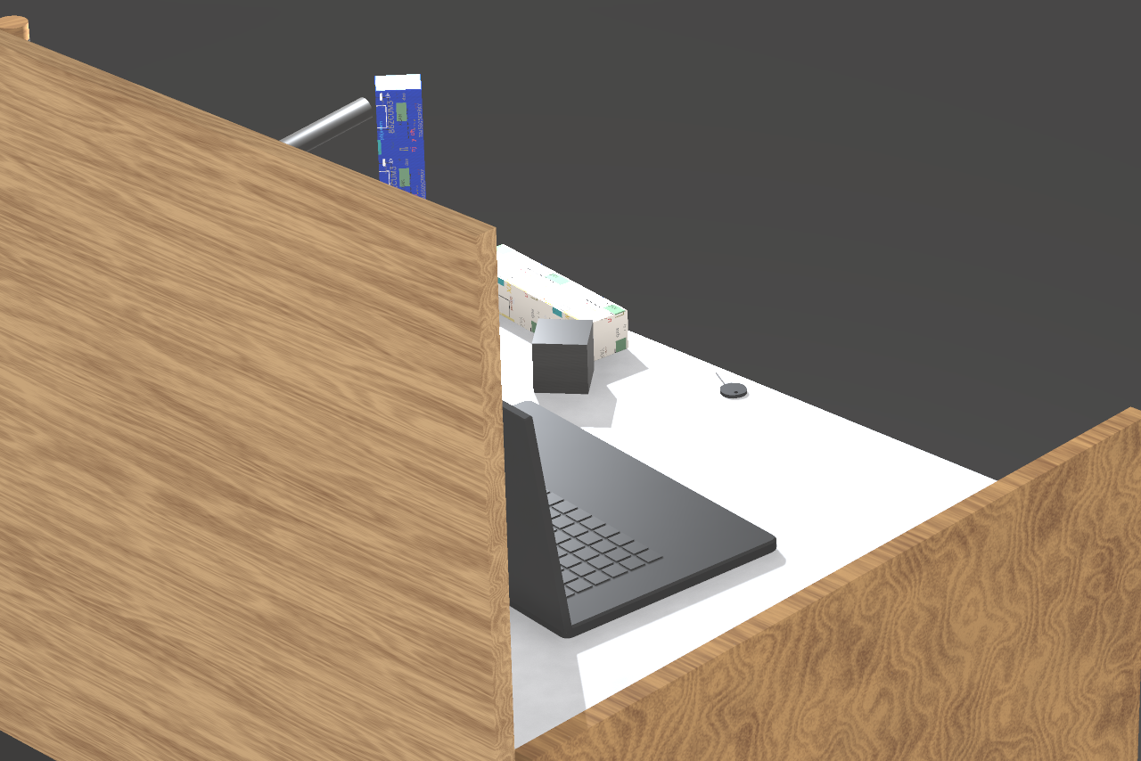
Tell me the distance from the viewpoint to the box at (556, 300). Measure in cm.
~435 centimetres
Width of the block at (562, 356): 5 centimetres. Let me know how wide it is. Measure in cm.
5 centimetres
